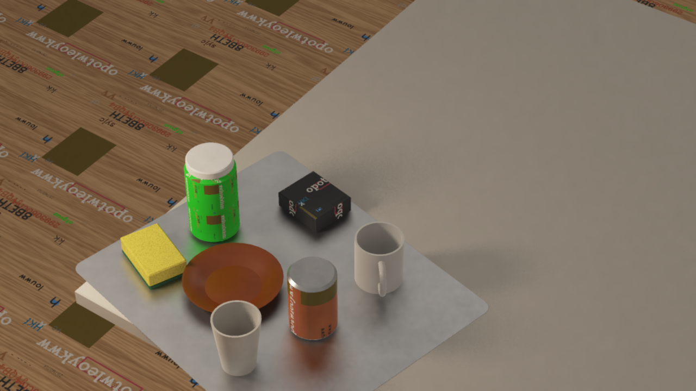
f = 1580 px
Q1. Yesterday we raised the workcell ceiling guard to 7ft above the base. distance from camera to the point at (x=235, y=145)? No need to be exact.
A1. 13ft from the camera.

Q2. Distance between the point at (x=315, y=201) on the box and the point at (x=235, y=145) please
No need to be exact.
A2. Roughly 4ft.

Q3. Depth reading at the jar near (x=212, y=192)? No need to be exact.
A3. 8ft, roughly.

